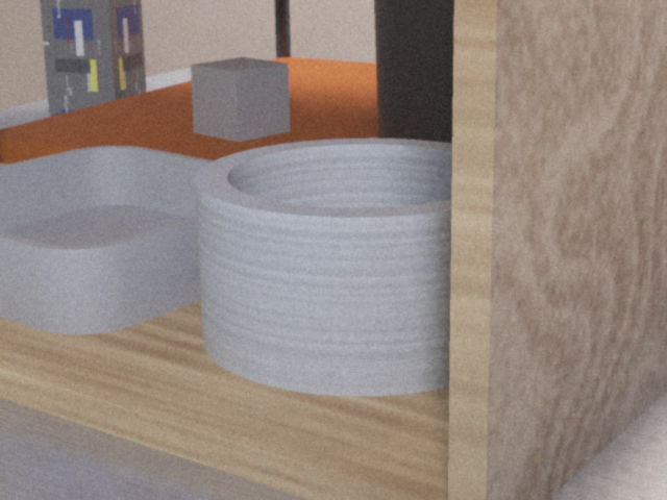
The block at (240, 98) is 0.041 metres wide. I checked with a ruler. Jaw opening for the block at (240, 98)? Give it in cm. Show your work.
True size = 4.1 cm (from the question)
Answer: 4.1 cm
